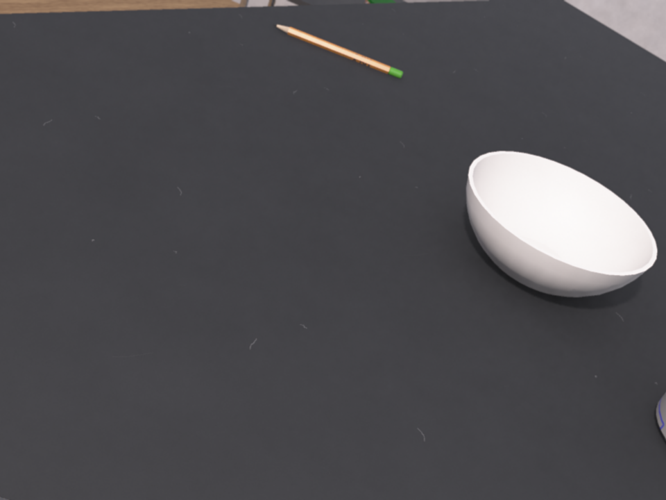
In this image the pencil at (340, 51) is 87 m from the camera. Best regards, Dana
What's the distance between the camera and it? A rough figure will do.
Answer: About 87 cm, going by the photo. Is 87 m a typo?
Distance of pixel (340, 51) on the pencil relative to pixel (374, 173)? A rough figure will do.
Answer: 22 cm
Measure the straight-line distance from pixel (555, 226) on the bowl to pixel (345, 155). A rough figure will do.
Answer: 18 cm
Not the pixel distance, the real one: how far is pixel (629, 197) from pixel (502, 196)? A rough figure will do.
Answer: 20 cm
